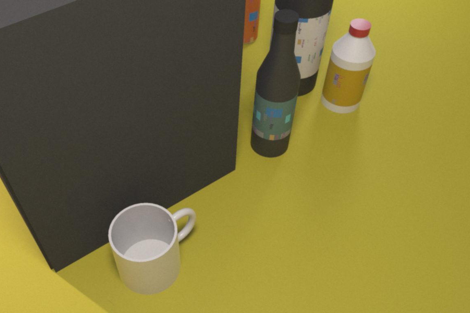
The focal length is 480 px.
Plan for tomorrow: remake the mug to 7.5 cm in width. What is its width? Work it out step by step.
Depth ≈ 58.1 cm
Opposite edges: (109, 233), (179, 255)
Size in pixels = √((179 − 109)² + (255 − 233)²) = 73 px
Physical size = depth × size in pixels / focal length = 58.1 × 73 / 480 = 8.8 cm
